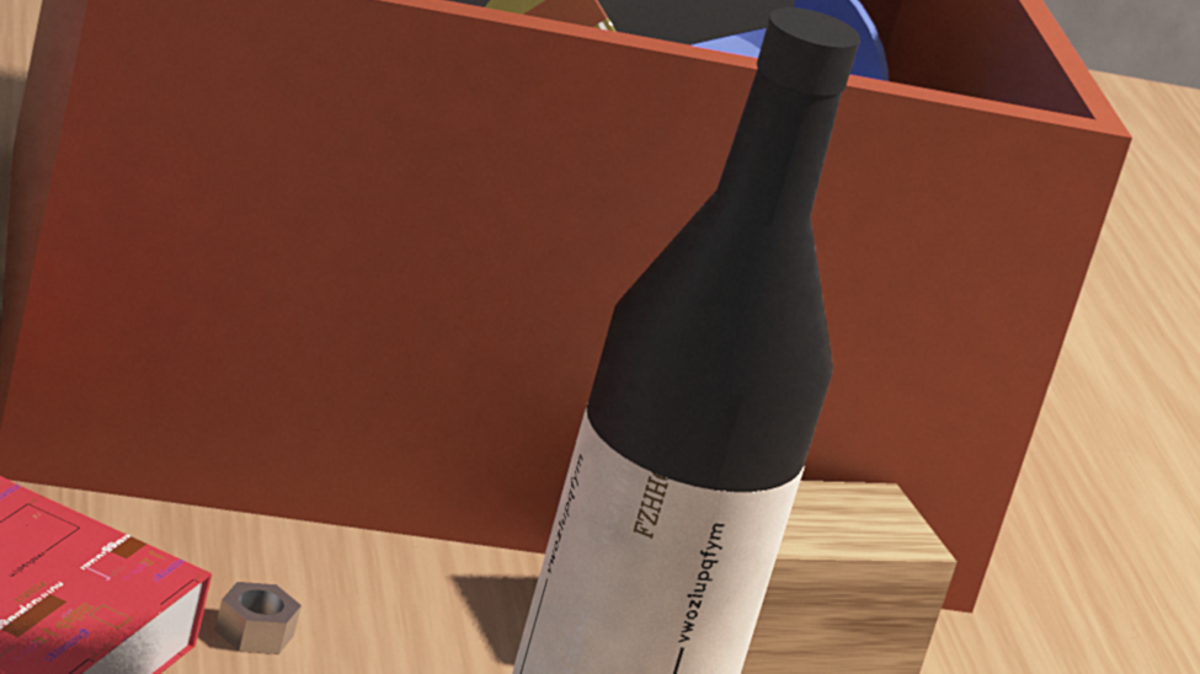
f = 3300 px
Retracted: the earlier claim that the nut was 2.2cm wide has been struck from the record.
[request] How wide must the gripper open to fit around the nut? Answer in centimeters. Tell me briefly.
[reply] Maybe 2.9cm.
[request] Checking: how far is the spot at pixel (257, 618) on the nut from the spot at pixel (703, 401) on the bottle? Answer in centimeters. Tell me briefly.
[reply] It comes to 22.4cm.
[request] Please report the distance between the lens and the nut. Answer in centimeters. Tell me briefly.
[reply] Maybe 119.2cm.
